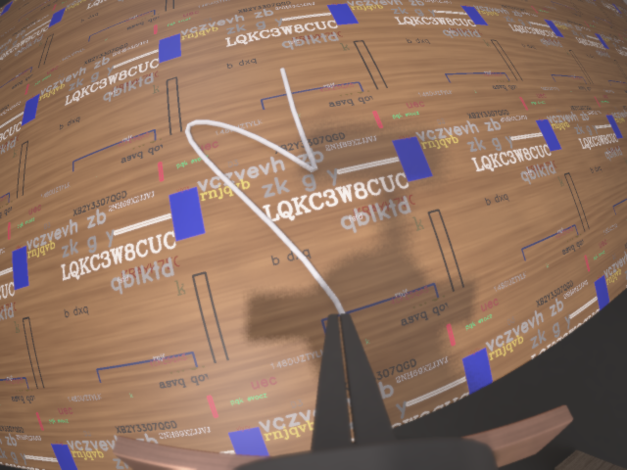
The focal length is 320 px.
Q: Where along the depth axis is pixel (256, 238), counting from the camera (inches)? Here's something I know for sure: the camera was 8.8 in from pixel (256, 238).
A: 8.8 in
